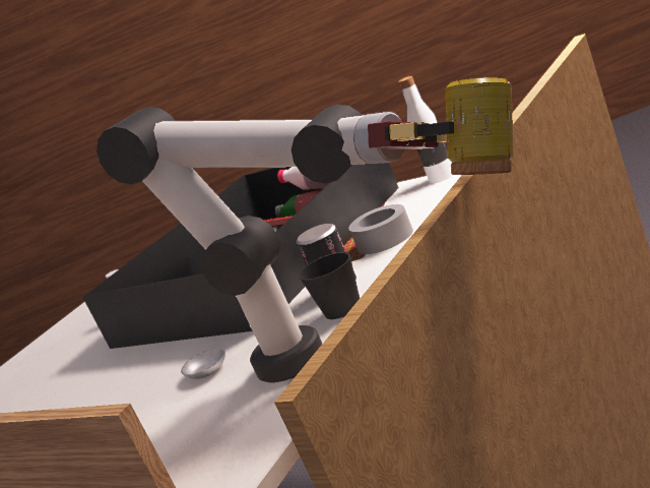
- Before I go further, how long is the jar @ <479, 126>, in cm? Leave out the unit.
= 11
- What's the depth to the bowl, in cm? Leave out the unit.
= 144.3
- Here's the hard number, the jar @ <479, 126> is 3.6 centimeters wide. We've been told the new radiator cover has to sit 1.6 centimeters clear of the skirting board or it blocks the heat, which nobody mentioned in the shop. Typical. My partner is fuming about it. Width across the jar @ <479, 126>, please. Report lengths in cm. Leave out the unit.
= 3.6
